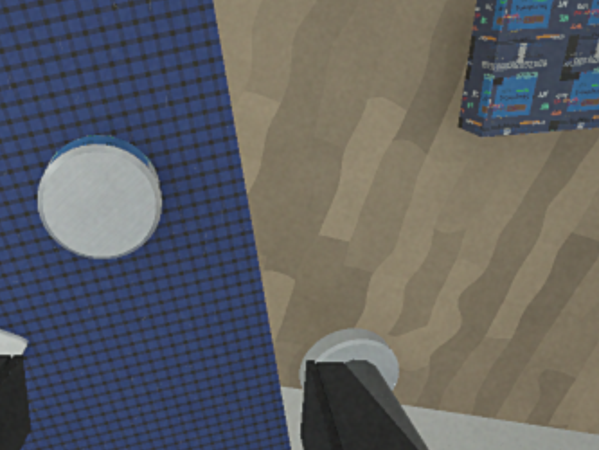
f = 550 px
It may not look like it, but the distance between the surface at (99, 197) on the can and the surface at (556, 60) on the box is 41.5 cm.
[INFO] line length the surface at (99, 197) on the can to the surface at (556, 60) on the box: 41.5 cm.
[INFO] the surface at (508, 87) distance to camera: 52.2 cm.
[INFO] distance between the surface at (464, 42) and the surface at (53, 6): 36.5 cm.
